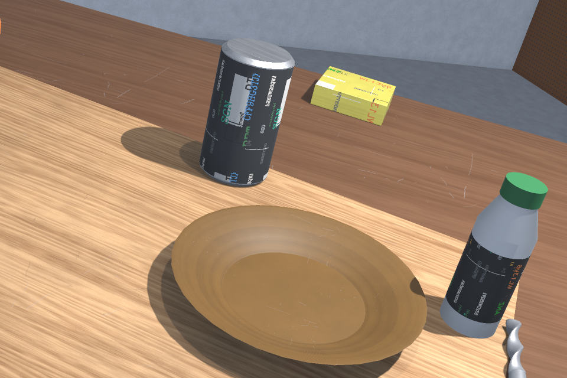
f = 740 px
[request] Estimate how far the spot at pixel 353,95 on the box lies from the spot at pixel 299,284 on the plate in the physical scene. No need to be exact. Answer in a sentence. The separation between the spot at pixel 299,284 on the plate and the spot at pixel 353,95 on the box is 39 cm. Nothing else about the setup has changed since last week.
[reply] The vector from the spot at pixel 299,284 on the plate to the spot at pixel 353,95 on the box has a length of 39 cm.
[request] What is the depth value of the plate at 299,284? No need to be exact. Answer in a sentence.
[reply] The plate at 299,284 has a depth from the camera of 56 cm.
